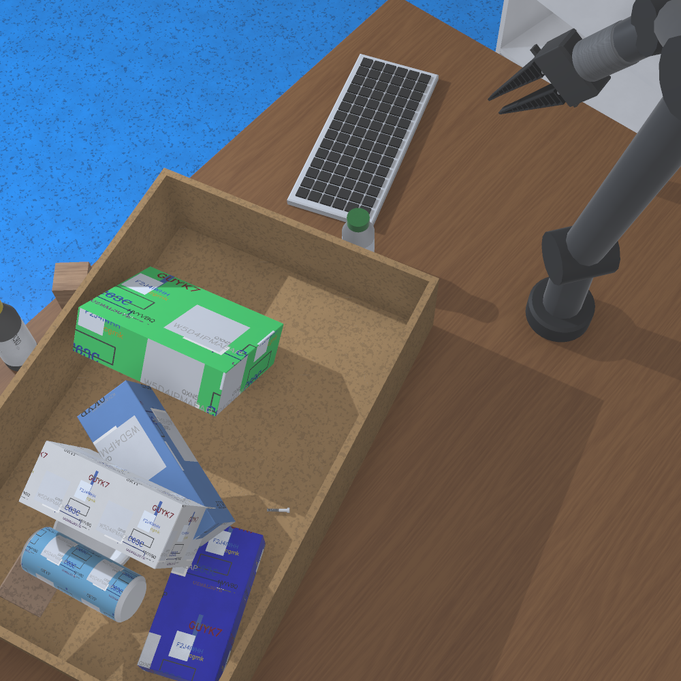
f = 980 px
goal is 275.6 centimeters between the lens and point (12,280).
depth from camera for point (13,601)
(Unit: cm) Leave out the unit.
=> 108.6
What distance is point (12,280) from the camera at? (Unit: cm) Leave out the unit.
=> 246.1
